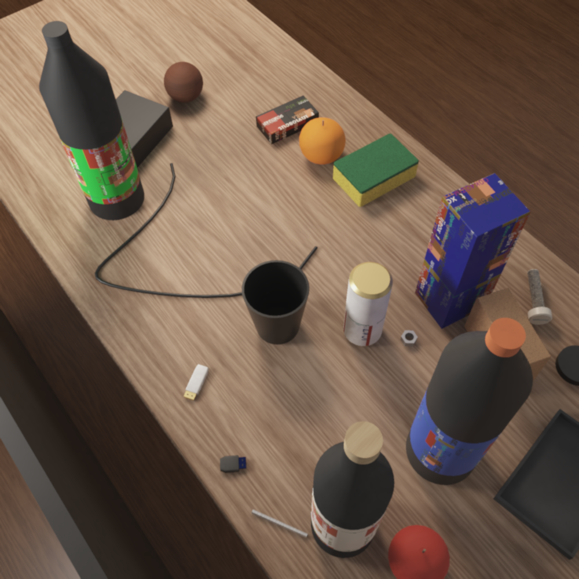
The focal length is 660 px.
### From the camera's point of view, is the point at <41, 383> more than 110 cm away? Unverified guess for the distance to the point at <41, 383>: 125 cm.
Yep.

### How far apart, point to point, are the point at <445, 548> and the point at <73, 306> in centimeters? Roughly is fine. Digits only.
142

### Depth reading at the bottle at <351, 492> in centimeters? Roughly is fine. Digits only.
58

